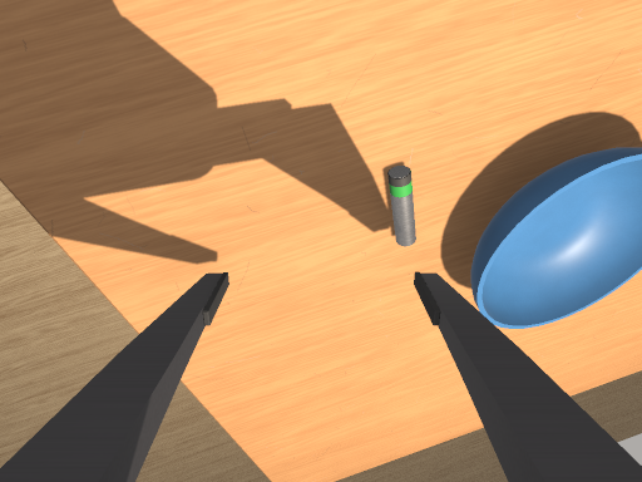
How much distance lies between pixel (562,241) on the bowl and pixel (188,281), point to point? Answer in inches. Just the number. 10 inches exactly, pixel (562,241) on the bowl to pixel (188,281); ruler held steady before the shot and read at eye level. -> 10
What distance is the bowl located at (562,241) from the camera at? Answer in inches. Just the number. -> 10.9
